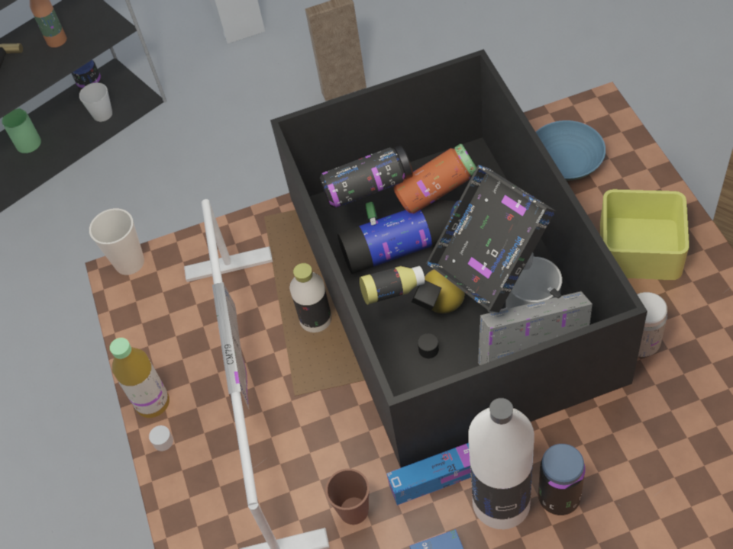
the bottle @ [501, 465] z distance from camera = 1.39 metres.
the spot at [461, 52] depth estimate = 3.32 metres.
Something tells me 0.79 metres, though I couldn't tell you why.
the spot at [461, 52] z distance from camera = 3.32 metres.
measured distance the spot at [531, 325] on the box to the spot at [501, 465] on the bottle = 0.31 metres.
